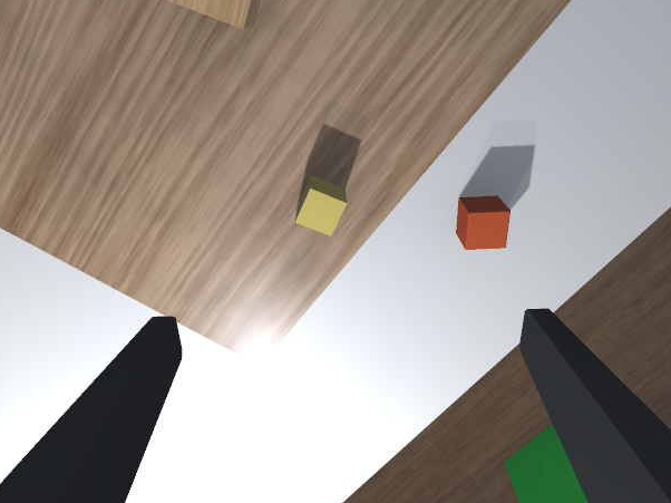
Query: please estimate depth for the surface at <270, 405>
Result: about 42.7 cm
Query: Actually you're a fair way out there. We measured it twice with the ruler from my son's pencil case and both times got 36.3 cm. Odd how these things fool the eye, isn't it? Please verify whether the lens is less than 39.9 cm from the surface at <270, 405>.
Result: yes
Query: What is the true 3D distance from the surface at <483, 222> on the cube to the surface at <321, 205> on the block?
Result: about 9 cm
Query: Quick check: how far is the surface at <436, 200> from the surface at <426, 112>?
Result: about 5.3 cm
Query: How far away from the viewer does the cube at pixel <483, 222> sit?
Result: about 27.3 cm
